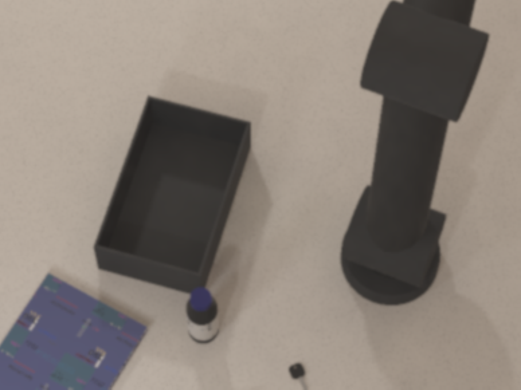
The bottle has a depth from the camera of 238 centimeters.
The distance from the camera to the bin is 258 centimeters.
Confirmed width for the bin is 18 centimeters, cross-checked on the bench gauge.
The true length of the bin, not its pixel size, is 28 centimeters.
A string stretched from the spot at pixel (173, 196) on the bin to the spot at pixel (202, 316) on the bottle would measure 26 centimeters.
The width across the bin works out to 18 centimeters.
